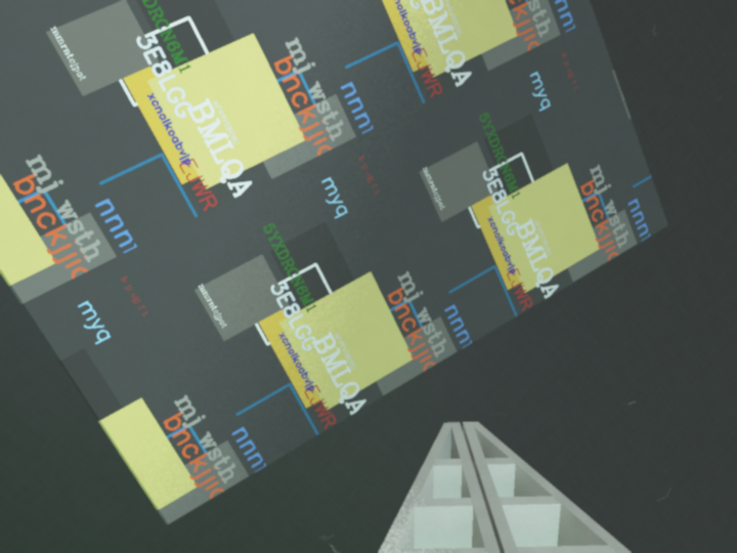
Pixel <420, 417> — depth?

27.5 centimeters

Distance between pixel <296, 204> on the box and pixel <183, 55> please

5.2 centimeters

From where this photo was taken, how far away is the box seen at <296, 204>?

18.1 centimeters

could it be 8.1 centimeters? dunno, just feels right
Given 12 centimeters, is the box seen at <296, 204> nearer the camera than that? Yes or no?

no

